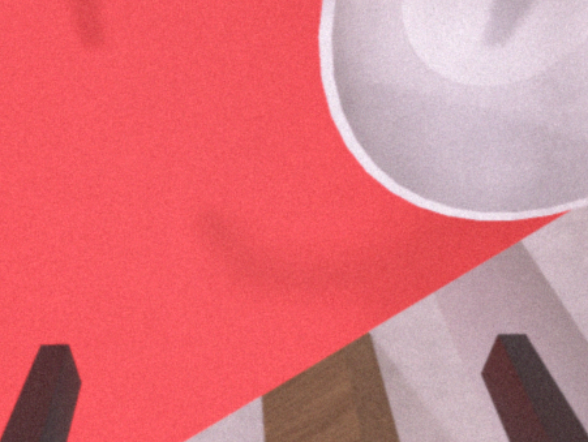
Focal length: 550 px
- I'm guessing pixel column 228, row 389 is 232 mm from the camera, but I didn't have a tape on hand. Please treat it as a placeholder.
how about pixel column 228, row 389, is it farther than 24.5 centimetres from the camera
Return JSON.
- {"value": true}
